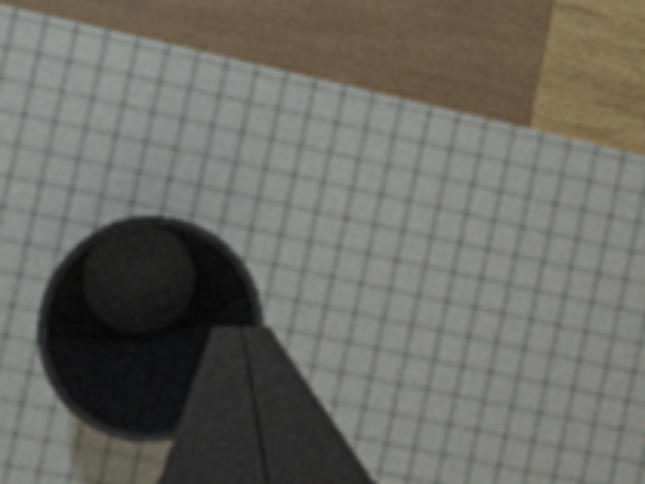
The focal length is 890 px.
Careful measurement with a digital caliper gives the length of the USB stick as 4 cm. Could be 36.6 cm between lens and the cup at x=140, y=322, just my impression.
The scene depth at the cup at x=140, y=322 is 41.3 cm.
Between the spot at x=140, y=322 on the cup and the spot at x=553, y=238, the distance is 20.4 cm.
